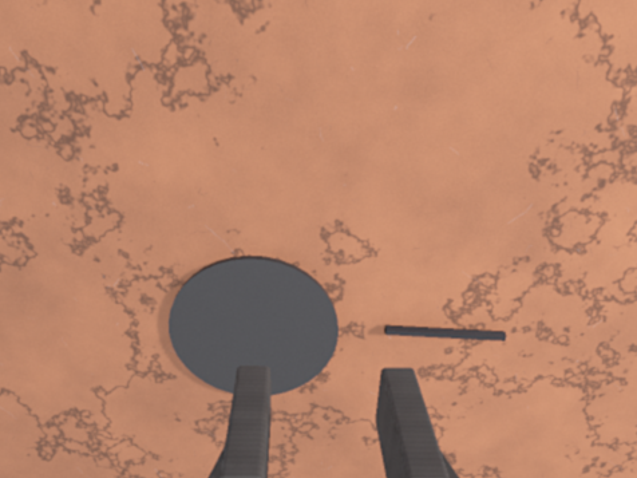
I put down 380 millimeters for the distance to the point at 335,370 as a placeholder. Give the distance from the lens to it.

292 millimeters

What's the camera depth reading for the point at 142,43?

205 millimeters

